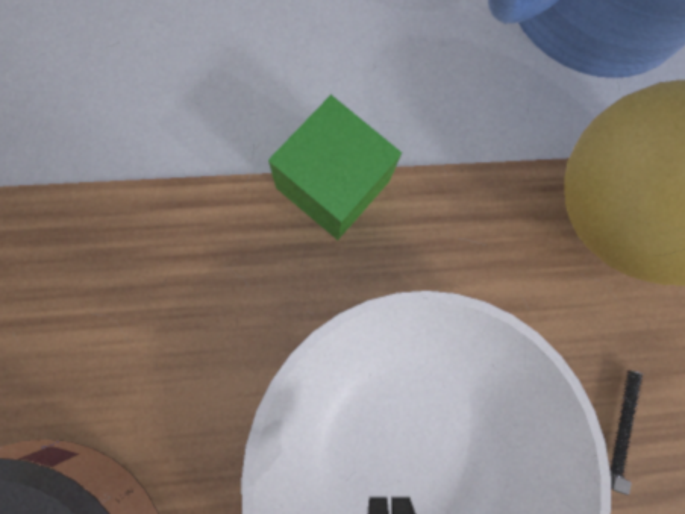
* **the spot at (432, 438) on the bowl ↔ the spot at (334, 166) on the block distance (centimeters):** 9.8
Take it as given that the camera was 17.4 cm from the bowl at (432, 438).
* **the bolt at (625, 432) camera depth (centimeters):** 17.5
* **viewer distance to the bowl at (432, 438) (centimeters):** 17.4
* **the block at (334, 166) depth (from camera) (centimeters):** 16
